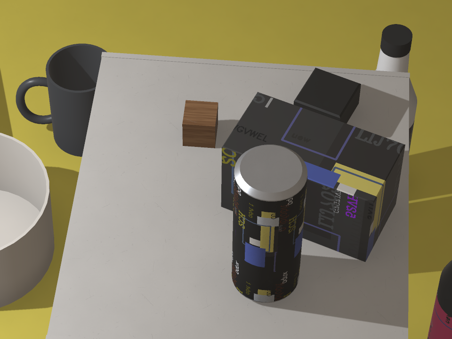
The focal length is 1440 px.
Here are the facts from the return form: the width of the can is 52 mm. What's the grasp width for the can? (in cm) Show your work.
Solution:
Actual size ≈ 5.2 cm (from the question)
There's nothing to calculate: the width is 5.2 cm.
